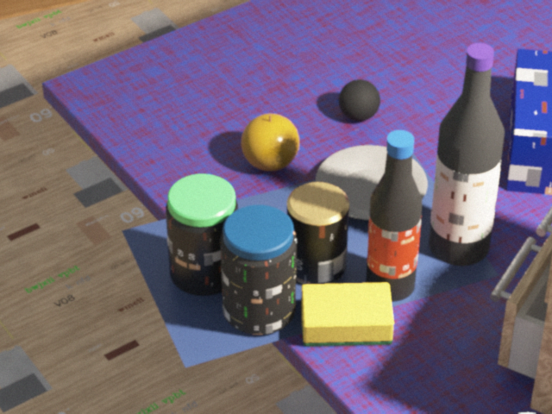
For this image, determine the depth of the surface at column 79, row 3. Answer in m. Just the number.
3.45

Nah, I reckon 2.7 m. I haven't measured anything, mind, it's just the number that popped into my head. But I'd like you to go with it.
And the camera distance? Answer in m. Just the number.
3.45

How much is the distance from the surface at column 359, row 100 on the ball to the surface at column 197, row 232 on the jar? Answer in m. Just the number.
0.39

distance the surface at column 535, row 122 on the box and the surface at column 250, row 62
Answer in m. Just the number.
0.45

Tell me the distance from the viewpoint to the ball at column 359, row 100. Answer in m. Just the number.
2.08

